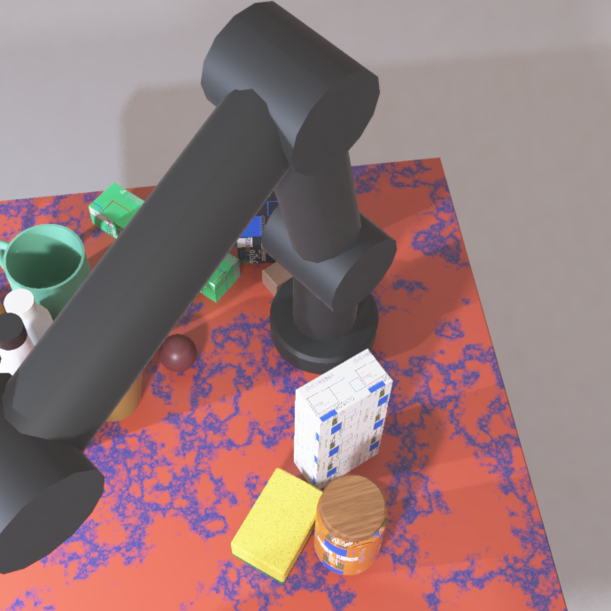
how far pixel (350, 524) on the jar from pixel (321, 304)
23.8 centimetres

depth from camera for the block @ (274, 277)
115.9 centimetres

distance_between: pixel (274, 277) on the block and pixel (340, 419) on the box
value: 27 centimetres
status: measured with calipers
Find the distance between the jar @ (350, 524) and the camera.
89.9 centimetres

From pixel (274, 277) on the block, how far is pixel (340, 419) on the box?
27 centimetres

